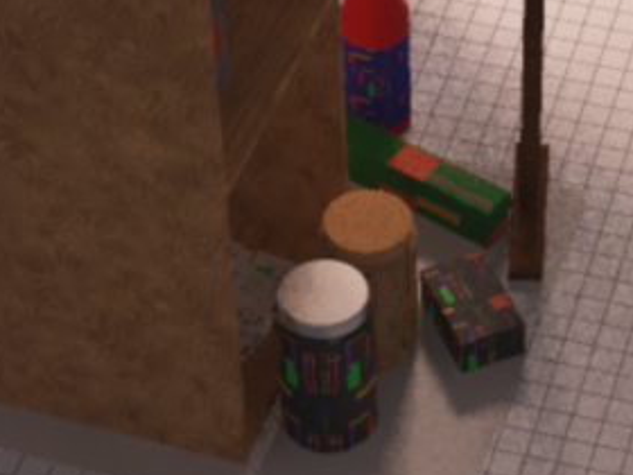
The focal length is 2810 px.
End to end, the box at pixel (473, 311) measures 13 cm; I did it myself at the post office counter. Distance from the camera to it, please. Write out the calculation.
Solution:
True size = 13.0 cm (given)
Edge pixels: (446, 264), (500, 361)
Apparent size = √((500 - 446)² + (361 - 264)²) = 111 px
Depth = focal length × true size / apparent size = 2810 × 13.0 / 111 = 329.1 cm
